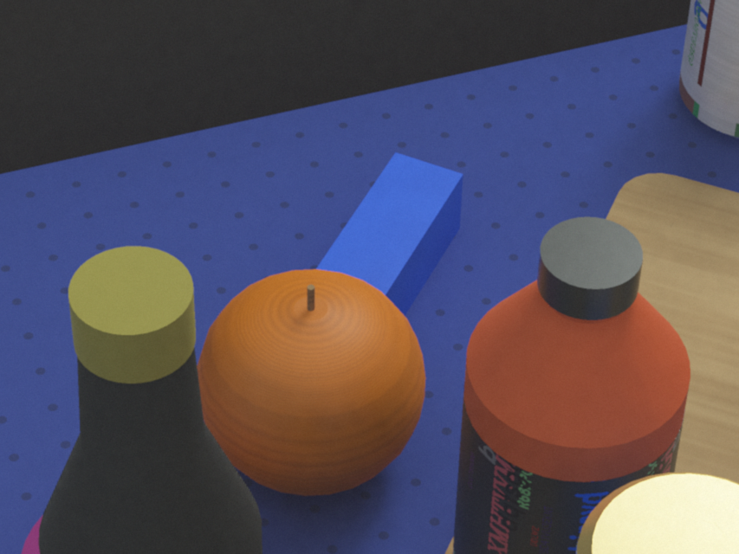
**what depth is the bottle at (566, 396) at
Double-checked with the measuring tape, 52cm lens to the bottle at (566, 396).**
52cm

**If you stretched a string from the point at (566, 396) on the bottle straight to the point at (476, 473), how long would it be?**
4cm

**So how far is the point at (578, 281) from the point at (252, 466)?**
12.5cm

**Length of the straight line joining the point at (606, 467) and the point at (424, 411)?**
11.9cm

